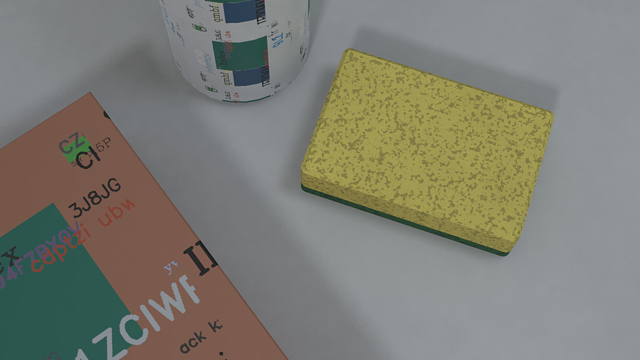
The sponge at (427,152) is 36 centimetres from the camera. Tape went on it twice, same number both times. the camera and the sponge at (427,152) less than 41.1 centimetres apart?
yes
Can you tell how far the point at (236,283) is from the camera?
36.5 centimetres
